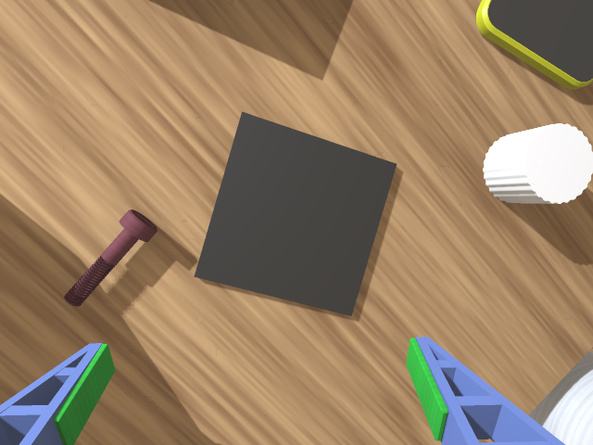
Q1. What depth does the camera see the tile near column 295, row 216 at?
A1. roughly 17.8 cm

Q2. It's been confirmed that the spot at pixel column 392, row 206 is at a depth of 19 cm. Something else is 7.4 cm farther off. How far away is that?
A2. 26.4 cm

